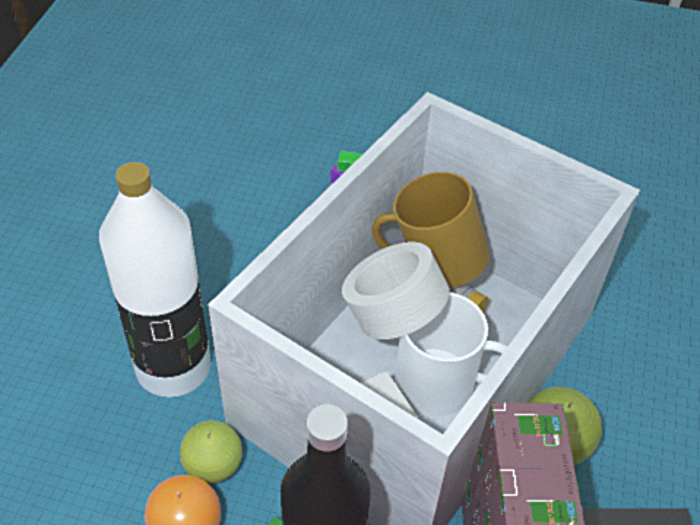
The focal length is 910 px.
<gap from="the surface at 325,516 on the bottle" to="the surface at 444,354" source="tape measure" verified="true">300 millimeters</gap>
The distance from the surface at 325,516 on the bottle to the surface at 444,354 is 300 millimeters.
